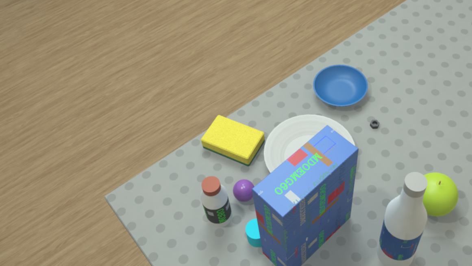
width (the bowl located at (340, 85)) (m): 0.11
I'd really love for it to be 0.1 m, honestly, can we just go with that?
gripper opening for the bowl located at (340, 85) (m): 0.11
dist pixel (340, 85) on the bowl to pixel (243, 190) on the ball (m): 0.33
